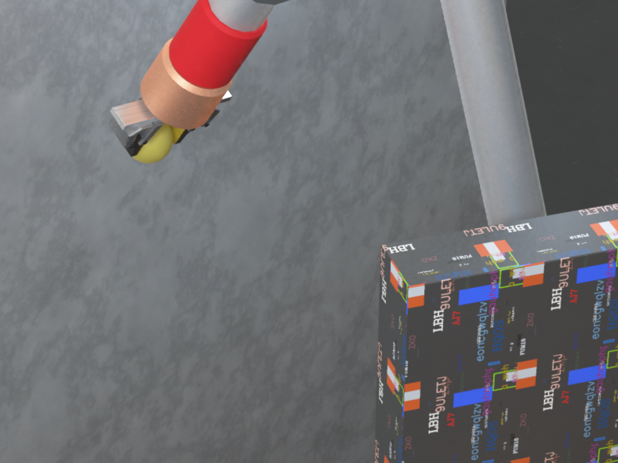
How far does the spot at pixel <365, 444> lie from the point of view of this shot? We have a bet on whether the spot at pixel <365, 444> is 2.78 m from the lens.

The camera is 2.7 m from the spot at pixel <365, 444>.

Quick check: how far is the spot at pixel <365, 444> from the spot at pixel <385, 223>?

The distance is about 0.29 m.

